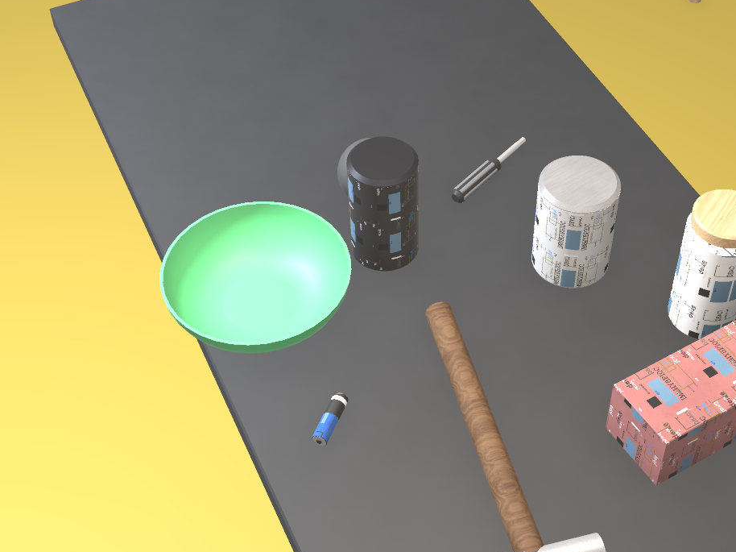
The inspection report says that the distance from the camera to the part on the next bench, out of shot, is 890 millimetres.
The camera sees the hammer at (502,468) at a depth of 1077 millimetres.
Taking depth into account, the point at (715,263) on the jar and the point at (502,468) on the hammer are 253 millimetres apart.
